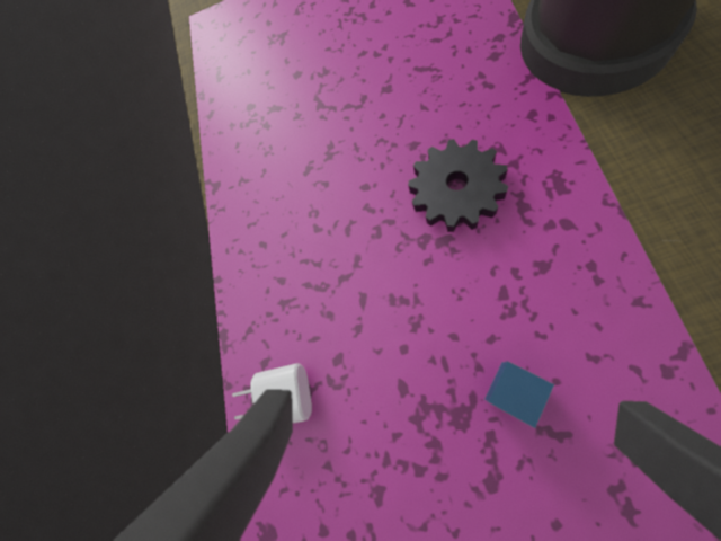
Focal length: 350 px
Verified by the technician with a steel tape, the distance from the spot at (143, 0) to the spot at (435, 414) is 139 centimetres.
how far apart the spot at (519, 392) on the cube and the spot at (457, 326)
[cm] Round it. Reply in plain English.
It comes to 5 centimetres.

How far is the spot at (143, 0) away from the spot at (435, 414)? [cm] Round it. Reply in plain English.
The answer is 139 centimetres.

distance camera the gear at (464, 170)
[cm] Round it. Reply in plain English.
The camera is 20 centimetres from the gear at (464, 170).

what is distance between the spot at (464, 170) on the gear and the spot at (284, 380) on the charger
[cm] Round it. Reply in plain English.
Straight line: 15 centimetres.

